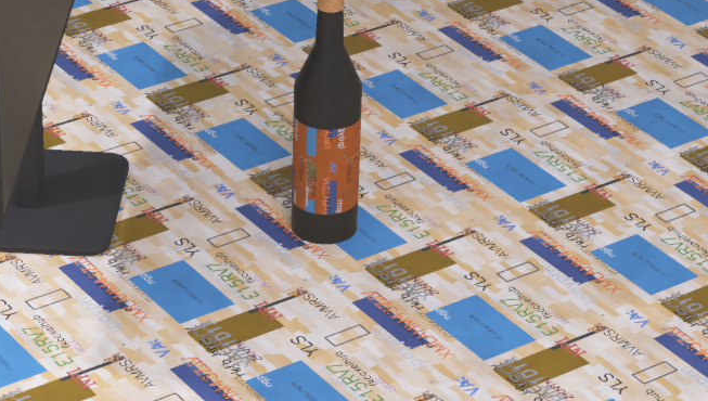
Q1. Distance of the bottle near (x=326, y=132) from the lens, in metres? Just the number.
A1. 2.92

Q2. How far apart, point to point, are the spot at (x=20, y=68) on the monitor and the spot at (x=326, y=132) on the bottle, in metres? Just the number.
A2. 0.36

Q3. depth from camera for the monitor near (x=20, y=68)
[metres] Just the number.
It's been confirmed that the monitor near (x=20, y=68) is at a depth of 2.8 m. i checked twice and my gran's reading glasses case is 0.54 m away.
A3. 2.8

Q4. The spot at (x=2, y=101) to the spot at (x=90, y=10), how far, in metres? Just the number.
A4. 0.81

